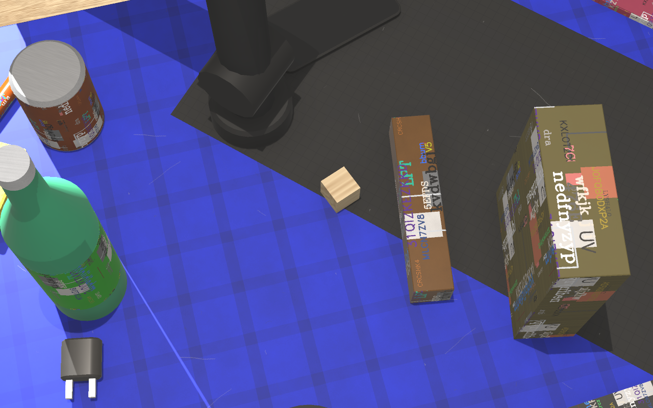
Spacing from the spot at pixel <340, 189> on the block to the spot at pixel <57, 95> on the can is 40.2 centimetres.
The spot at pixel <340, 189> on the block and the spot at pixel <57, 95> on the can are 40.2 centimetres apart.
